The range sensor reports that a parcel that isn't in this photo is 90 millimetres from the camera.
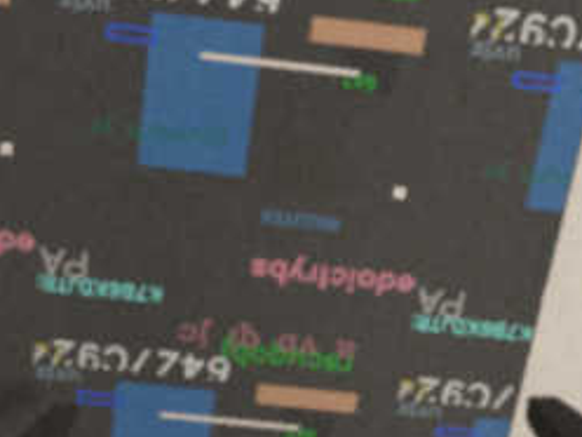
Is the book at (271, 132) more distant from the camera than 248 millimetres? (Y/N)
N.

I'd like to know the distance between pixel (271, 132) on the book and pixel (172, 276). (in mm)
41

